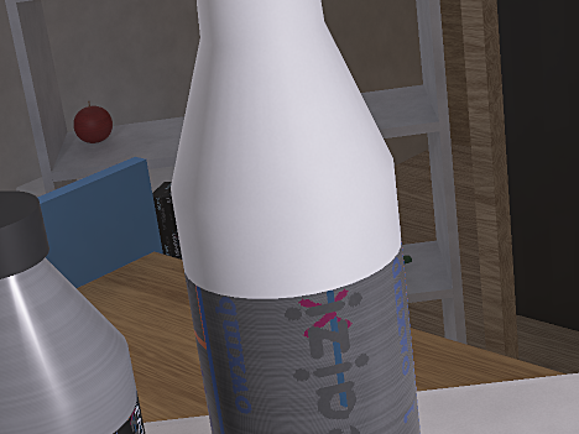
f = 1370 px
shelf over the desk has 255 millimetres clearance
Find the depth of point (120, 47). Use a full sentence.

The distance between the lens and point (120, 47) is 3532 millimetres.

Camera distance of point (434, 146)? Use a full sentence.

The camera sees point (434, 146) at a depth of 2186 millimetres.

